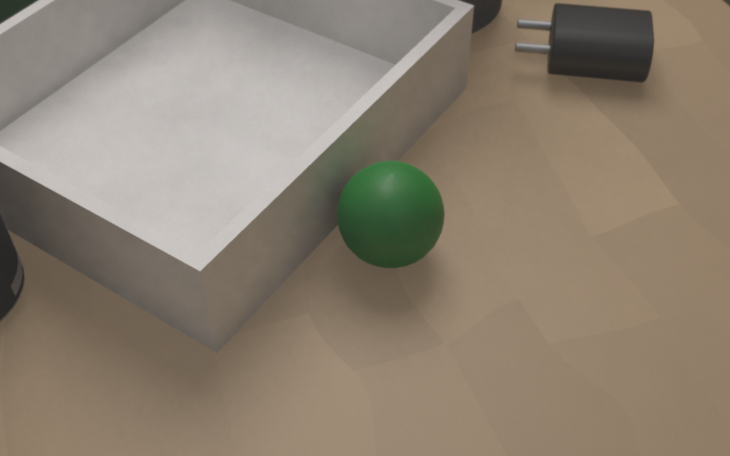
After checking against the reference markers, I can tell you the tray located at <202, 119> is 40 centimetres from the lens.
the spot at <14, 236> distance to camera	35.7 centimetres.
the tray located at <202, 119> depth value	40 centimetres.
